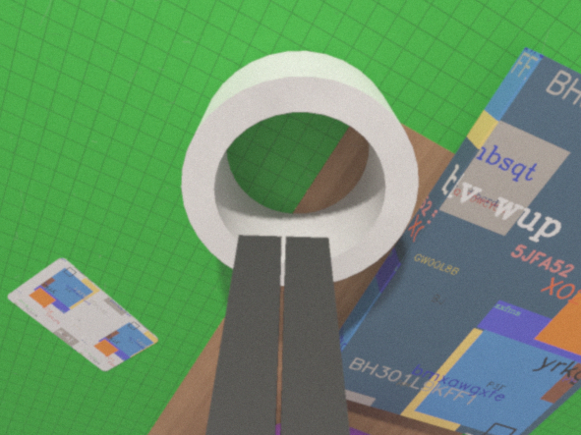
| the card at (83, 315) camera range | 30.7 cm |
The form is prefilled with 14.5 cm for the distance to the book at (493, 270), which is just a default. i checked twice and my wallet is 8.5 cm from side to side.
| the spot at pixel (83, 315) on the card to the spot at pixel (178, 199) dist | 11.3 cm |
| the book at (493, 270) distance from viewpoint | 26.8 cm |
